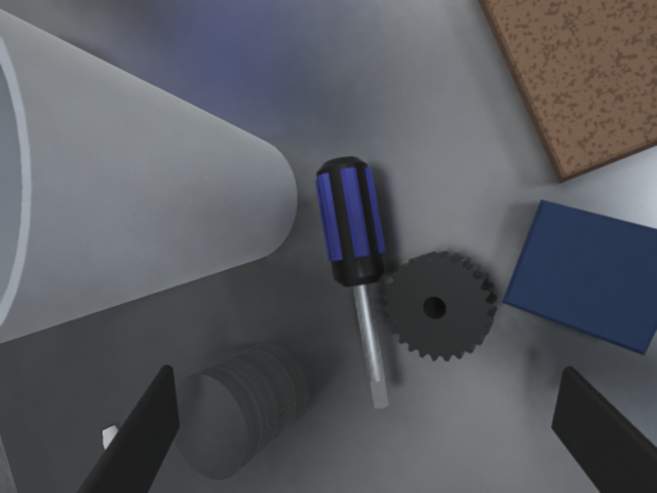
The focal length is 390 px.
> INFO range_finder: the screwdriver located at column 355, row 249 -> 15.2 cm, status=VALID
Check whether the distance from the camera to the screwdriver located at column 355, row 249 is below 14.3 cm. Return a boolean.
false
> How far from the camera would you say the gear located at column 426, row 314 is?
14.5 cm
